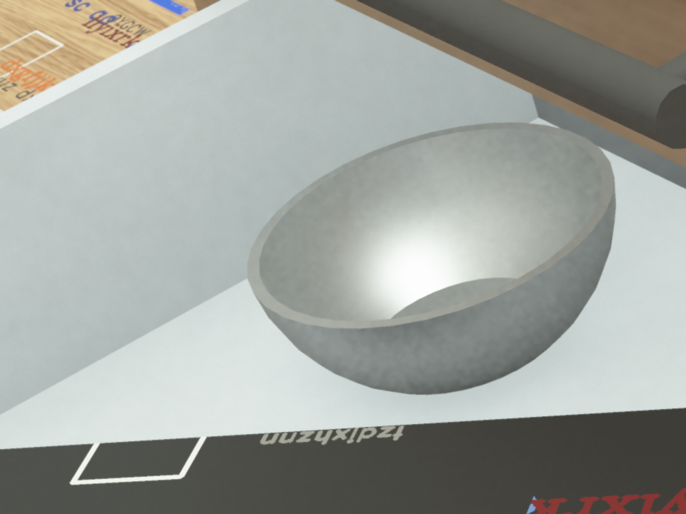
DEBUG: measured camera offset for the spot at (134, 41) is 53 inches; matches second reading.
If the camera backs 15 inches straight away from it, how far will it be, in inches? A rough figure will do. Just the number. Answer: 68
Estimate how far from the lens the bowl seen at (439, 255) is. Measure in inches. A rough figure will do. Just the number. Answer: 26
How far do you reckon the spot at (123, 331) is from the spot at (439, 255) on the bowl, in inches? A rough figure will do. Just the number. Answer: 3
